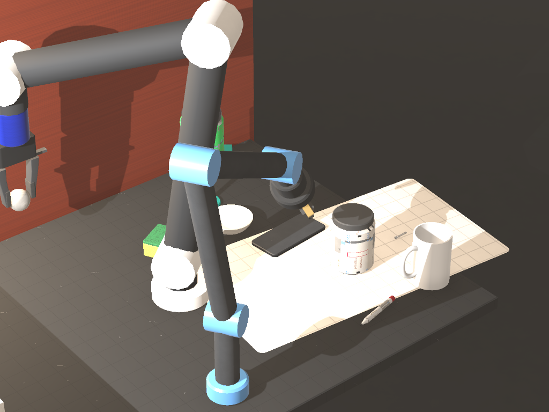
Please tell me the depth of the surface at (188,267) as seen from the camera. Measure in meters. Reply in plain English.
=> The surface at (188,267) is at a depth of 2.75 metres.
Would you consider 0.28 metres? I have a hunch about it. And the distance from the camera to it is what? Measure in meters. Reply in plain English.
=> The camera sees the surface at (188,267) at a depth of 2.75 metres.
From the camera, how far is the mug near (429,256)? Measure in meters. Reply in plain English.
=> The camera sees the mug near (429,256) at a depth of 2.82 metres.
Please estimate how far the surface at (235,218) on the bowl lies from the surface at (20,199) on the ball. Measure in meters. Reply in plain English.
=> A string stretched from the surface at (235,218) on the bowl to the surface at (20,199) on the ball would measure 0.49 metres.
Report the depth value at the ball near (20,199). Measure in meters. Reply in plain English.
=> The ball near (20,199) is at a depth of 2.79 metres.
